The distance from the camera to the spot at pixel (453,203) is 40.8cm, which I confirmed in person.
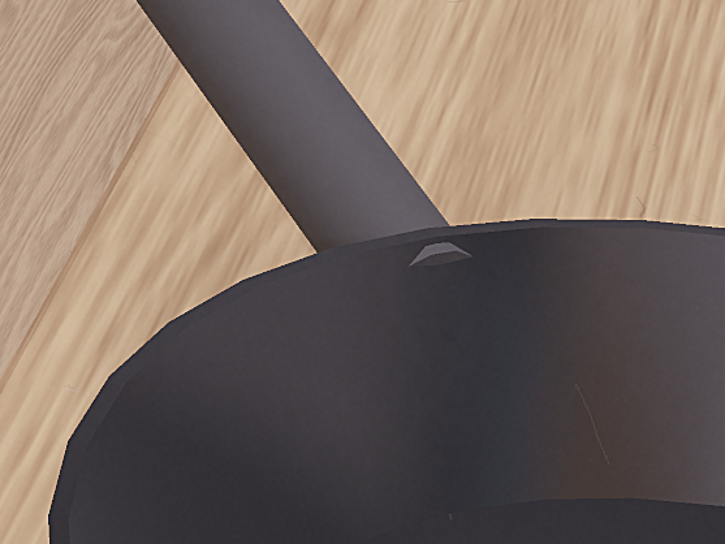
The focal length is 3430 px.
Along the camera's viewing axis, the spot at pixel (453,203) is 40.8cm out.
